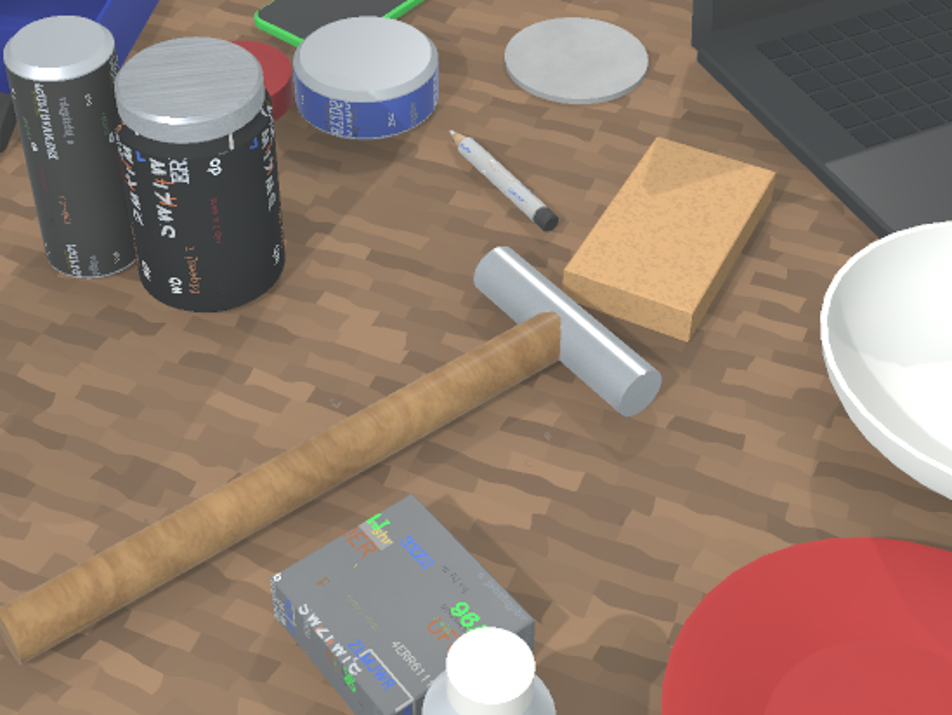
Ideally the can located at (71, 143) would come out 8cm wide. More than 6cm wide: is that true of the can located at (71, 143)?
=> nope
